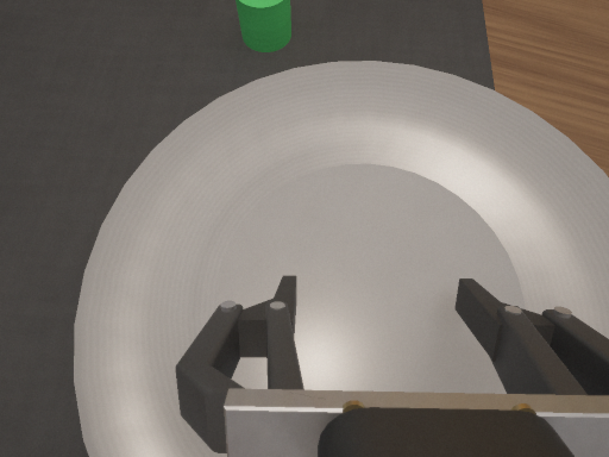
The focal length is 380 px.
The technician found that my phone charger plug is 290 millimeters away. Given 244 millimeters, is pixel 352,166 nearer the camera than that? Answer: yes
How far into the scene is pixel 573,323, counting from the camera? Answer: about 110 millimeters
